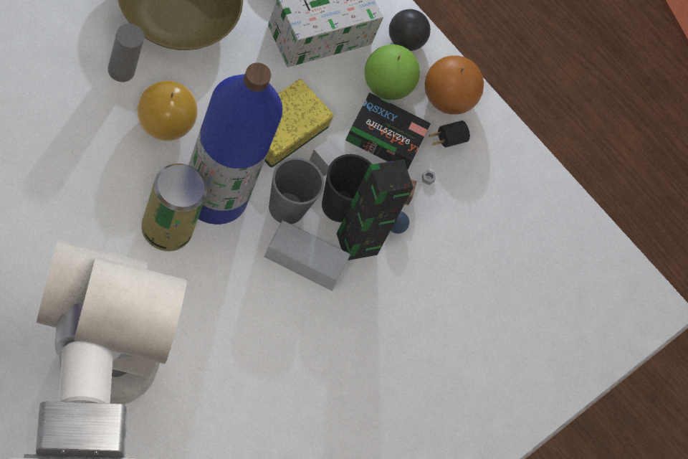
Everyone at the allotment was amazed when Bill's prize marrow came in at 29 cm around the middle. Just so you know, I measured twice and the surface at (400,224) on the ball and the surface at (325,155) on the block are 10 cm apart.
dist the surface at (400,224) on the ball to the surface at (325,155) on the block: 10 cm
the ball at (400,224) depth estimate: 214 cm
